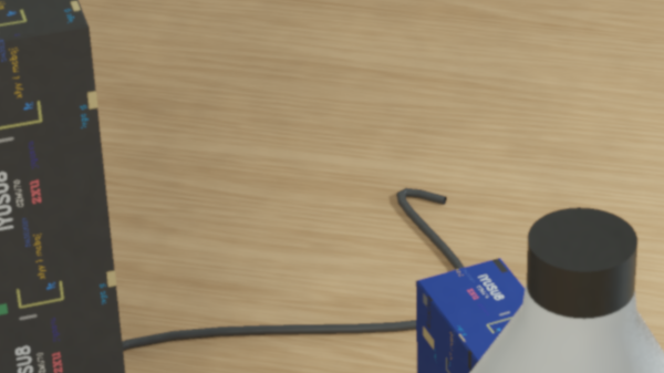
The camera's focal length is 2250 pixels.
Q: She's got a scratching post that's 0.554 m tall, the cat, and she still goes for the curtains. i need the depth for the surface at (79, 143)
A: 0.745 m.
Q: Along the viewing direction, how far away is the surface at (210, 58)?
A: 1.294 m.
